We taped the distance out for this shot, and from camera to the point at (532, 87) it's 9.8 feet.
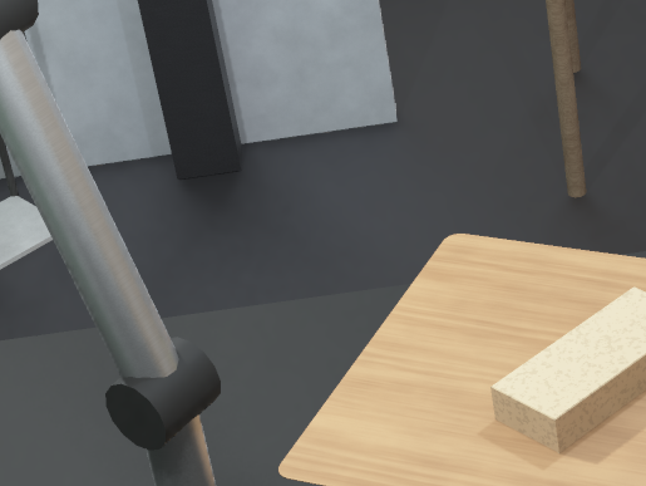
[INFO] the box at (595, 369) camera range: 4.5 feet
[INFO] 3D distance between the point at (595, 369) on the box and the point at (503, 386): 0.2 feet
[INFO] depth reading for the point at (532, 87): 9.8 feet
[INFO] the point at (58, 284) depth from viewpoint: 9.1 feet
